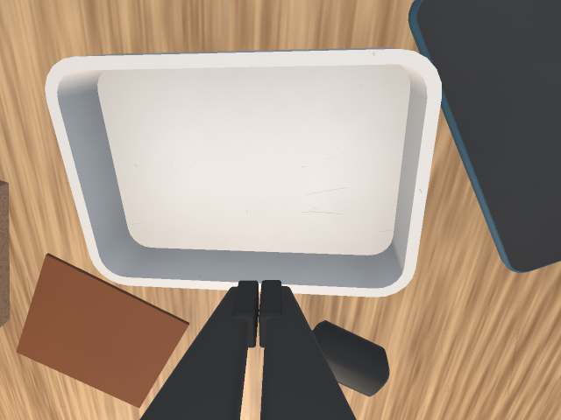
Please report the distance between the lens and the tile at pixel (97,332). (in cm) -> 24.8
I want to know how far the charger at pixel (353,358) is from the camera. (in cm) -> 20.5
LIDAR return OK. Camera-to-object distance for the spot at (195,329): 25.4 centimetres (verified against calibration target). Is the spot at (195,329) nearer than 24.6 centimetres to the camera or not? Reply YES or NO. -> NO
